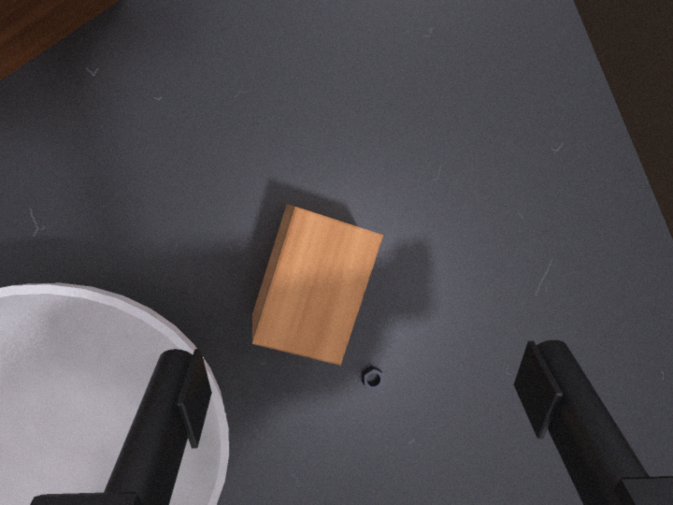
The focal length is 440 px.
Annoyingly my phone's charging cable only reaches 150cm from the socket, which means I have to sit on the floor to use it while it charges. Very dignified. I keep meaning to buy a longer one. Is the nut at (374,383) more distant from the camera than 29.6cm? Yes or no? No
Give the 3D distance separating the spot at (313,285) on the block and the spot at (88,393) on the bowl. Approximately 11.3cm
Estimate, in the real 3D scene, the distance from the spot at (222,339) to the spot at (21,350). Approximately 8cm
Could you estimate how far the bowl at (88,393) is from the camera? Approximately 18.8cm
